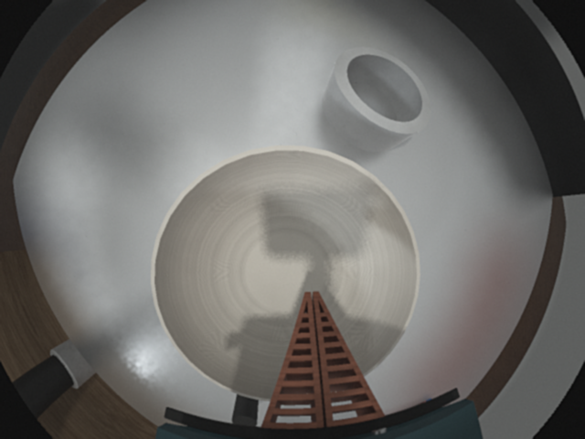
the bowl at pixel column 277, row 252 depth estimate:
0.167 m.
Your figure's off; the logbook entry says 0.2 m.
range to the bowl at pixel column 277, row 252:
0.2 m.
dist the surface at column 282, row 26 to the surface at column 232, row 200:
0.287 m.
